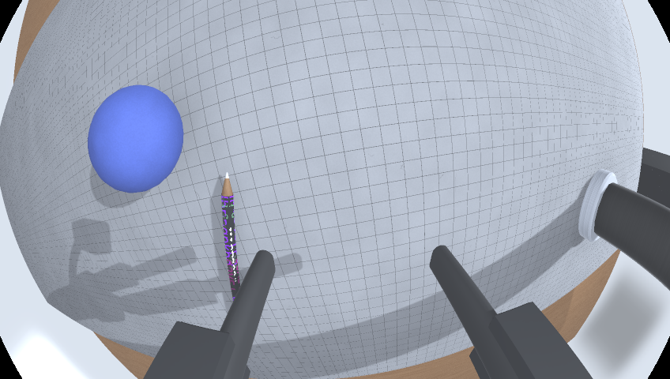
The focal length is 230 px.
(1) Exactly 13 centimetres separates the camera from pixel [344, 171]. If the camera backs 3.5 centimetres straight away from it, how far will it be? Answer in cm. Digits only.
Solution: 16.5
